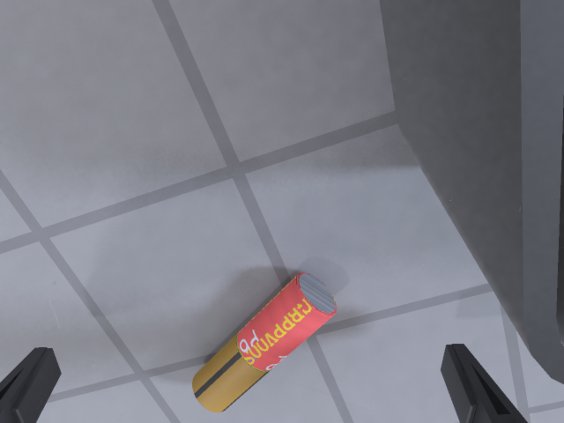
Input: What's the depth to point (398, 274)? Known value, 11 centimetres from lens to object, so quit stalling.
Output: 11 centimetres, as you mentioned.
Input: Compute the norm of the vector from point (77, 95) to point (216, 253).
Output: I get 4 centimetres.
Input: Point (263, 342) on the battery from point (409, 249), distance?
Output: I get 4 centimetres.
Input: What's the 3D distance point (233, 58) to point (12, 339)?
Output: Straight line: 10 centimetres.
